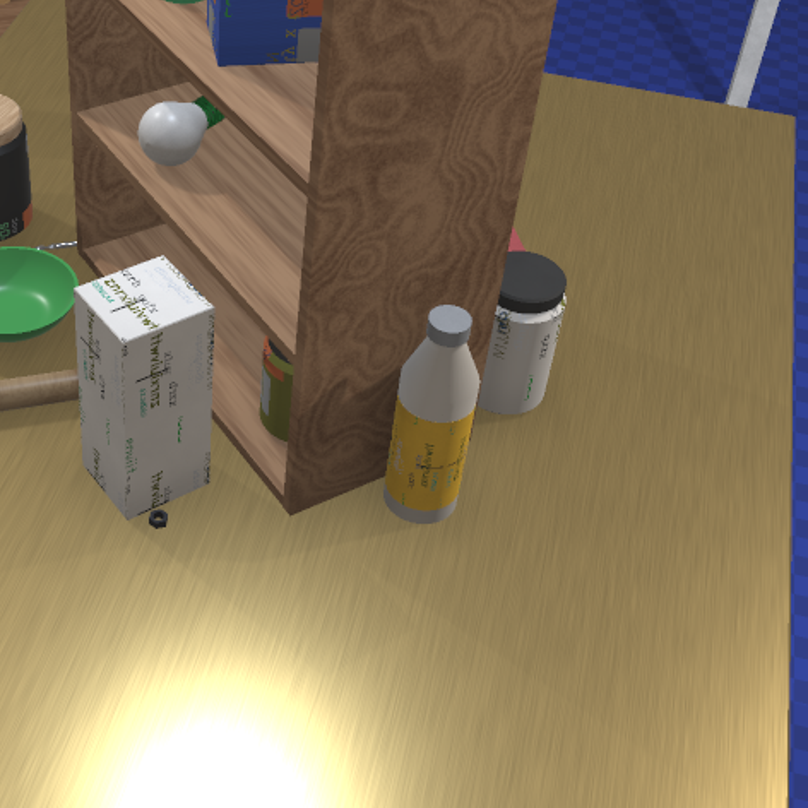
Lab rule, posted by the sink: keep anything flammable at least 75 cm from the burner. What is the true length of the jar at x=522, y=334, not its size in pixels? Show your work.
Distance from the camera ≈ 119.5 cm
Opposite edges: (509, 414), (541, 256)
Apparent size = √((541 − 509)² + (414 − 256)²) = 161 px
Focal length ≈ 1500 px
Real size = distance from the camera × apparent size ÷ focal length = 119.5 × 161 ÷ 1500 = 12.8 cm
